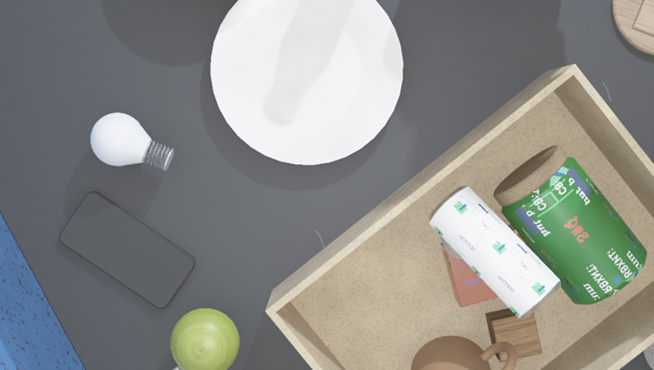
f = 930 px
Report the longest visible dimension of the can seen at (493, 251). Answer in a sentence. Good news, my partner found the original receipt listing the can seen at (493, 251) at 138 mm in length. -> It's 138 mm long.
